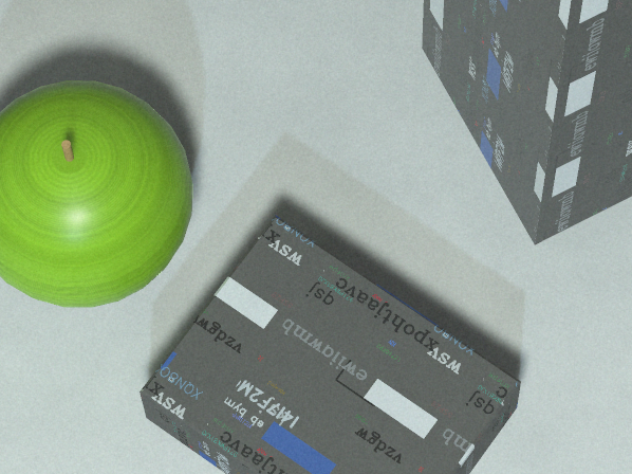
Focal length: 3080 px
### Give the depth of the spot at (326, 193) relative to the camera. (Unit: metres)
About 0.911 m

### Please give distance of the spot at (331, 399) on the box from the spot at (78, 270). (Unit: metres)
About 0.079 m

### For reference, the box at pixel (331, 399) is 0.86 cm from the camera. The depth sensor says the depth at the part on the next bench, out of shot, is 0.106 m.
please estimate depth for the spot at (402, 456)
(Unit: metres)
About 0.854 m

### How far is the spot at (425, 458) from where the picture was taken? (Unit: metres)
About 0.854 m

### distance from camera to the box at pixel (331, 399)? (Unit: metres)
That 0.86 cm doesn't fit this picture. I'd estimate 0.86 m.

